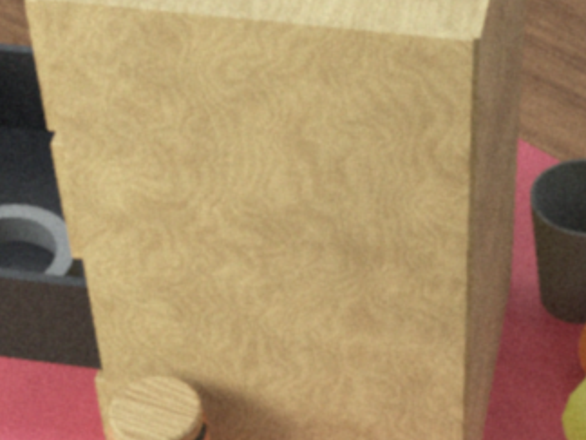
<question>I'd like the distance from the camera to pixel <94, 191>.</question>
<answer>It's roughly 114.3 centimeters from the lens.</answer>
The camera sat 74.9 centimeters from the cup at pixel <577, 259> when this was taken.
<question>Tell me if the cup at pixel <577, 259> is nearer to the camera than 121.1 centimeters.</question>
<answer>yes</answer>
